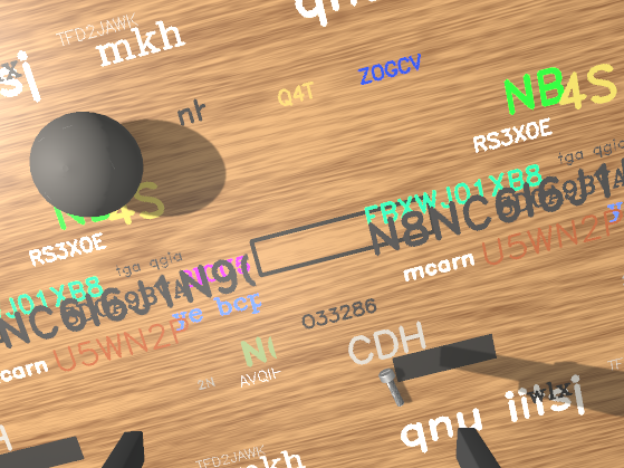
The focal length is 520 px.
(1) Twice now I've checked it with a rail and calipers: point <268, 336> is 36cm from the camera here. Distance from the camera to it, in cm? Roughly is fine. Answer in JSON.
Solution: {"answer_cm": 36}
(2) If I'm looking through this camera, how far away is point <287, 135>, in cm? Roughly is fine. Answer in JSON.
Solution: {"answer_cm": 34}
